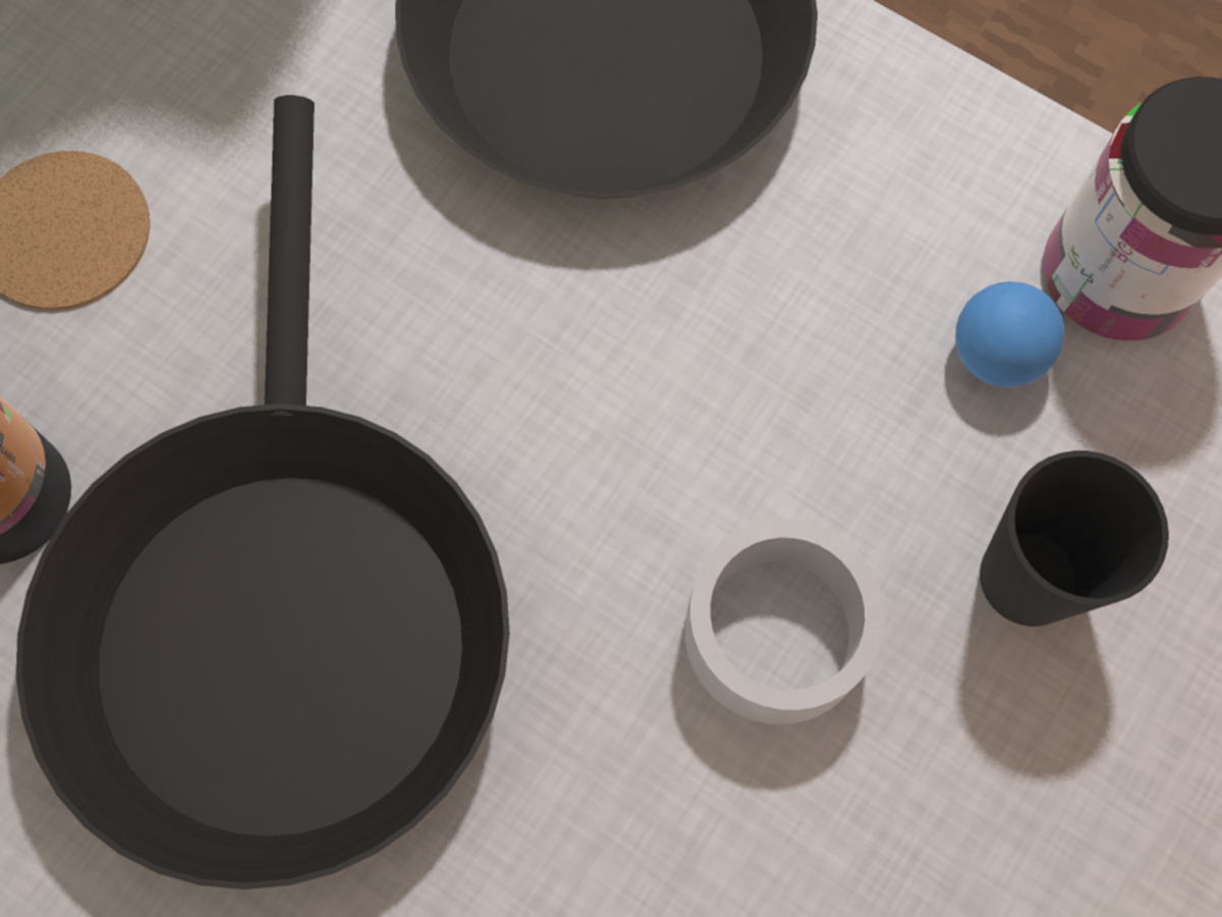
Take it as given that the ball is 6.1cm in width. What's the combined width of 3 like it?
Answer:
18.3cm
